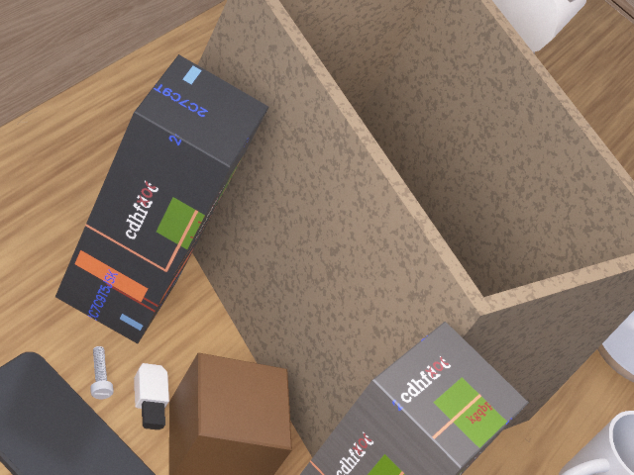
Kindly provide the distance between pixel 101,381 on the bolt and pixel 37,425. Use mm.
Close to 55 millimetres.
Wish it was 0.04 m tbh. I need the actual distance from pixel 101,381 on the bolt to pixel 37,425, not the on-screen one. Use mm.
My estimate is 55 millimetres.
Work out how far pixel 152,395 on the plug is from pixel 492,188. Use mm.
I get 309 millimetres.
